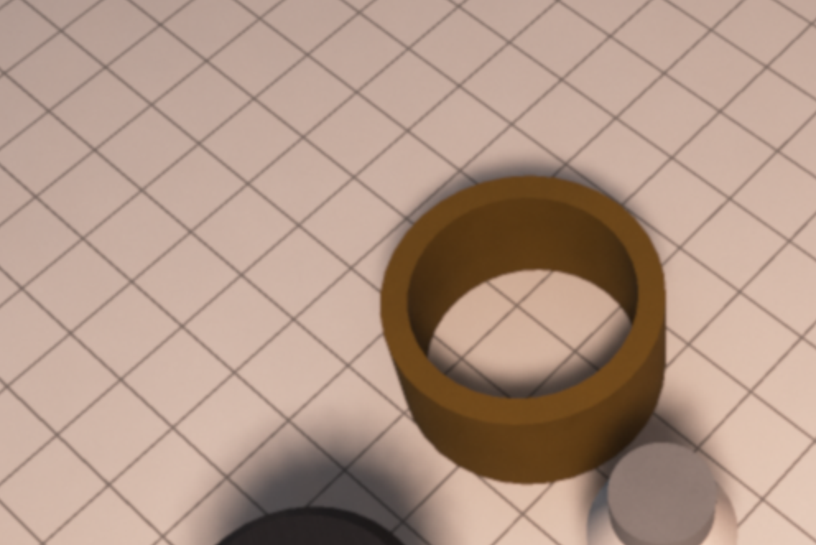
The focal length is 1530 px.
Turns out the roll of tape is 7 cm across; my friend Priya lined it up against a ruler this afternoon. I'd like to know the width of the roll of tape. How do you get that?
Actual size ≈ 7.0 cm (your figure)
No estimate is needed, so the answer is 7.0 cm.
